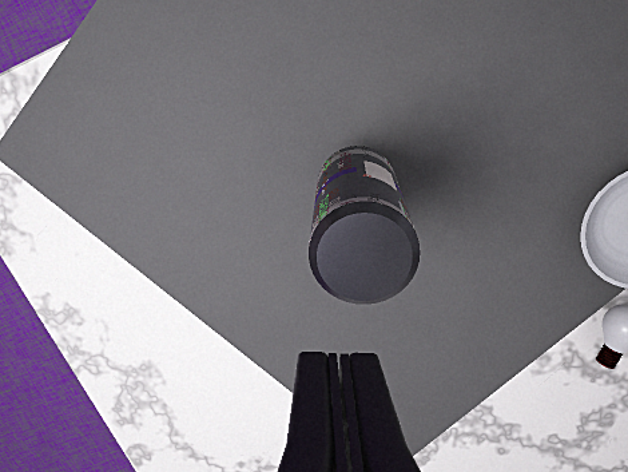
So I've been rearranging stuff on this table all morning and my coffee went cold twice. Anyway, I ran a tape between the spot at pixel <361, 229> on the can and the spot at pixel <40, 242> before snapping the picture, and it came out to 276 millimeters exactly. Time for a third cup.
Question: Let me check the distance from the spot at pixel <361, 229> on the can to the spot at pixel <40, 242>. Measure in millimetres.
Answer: 276 millimeters.

